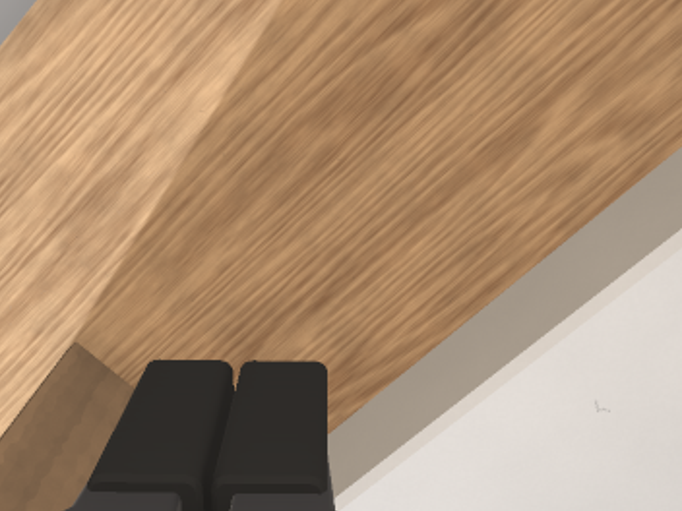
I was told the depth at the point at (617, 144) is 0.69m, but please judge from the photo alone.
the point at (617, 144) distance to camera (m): 0.81
